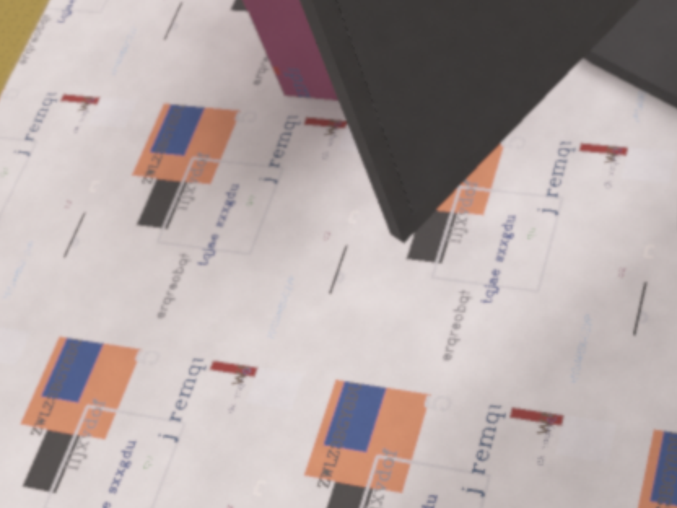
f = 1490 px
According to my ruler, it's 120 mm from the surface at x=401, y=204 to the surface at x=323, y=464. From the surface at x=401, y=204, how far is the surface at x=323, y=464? 120 mm
